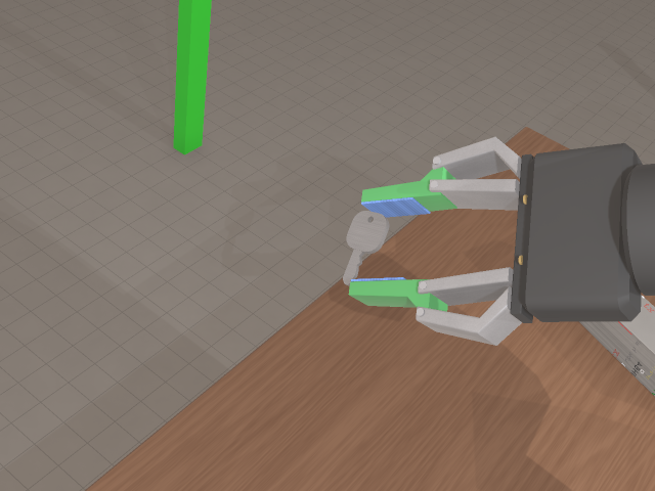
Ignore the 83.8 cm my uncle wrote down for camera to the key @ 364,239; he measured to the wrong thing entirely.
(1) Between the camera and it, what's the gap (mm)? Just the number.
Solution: 507
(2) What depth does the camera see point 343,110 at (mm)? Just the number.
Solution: 2112
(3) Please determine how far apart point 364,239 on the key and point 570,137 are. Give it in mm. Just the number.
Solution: 1807
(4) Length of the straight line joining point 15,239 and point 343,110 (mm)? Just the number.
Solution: 875
